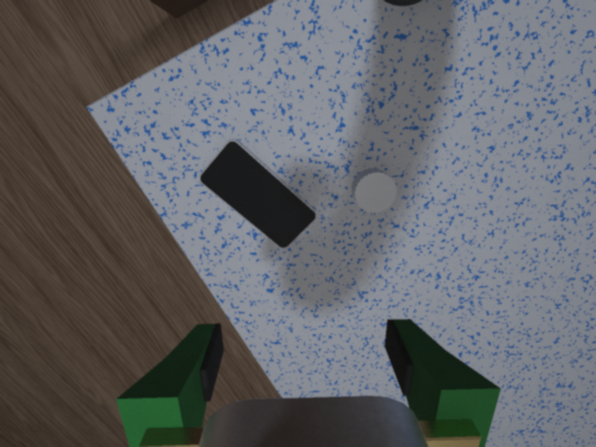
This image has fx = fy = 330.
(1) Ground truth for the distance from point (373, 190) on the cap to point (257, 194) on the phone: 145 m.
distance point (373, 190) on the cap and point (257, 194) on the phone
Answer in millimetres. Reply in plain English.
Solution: 145 m can't be right. It looks like about 145 mm.
